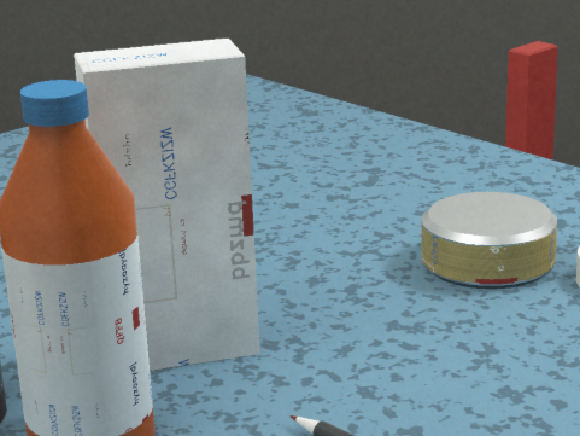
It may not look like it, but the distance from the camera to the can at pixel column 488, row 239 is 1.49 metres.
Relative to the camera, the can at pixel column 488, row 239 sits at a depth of 1.49 metres.
